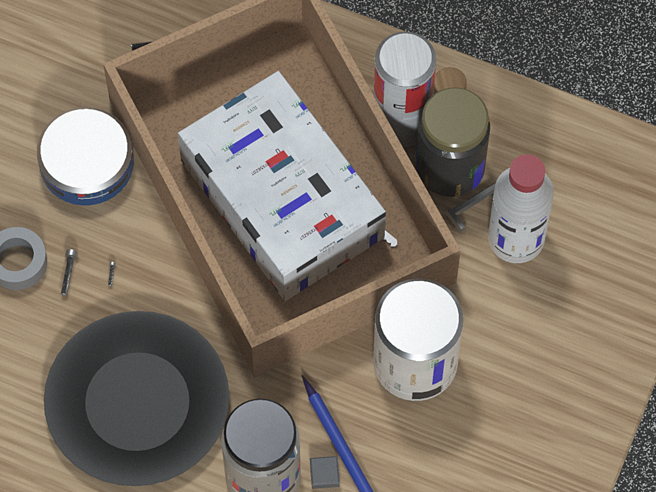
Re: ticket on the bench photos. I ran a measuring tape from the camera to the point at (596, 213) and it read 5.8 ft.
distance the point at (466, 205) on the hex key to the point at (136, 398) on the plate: 0.8 ft
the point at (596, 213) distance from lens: 5.8 ft
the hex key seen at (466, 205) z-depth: 5.8 ft
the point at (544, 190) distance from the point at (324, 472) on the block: 0.7 ft
